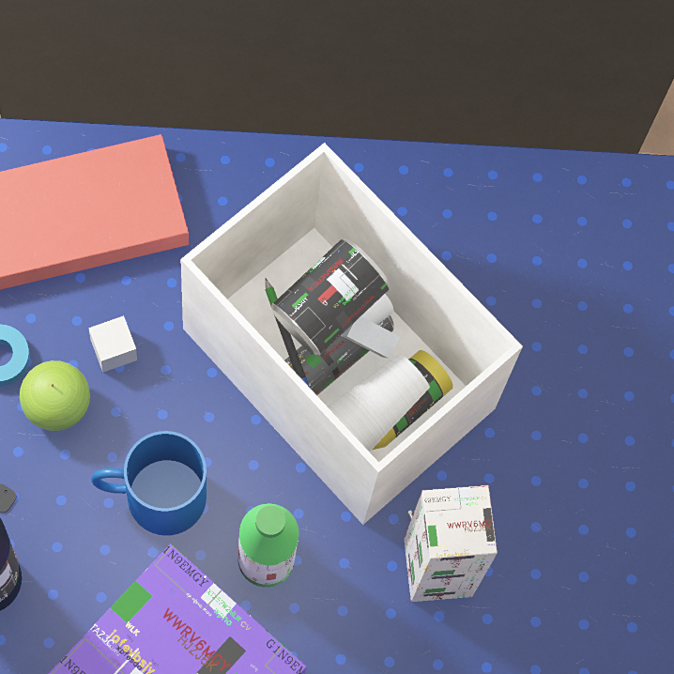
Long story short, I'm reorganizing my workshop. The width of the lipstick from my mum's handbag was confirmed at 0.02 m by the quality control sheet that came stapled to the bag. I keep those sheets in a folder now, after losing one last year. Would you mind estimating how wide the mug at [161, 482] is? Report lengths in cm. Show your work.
Depth ≈ 223.0 cm
Opposite edges: (130, 451), (201, 513)
Size in the image = √((201 - 130)² + (513 - 451)²) = 94 px
Focal length ≈ 2100 px
True size = depth × size in the image / focal length = 223.0 × 94 / 2100 = 10.0 cm
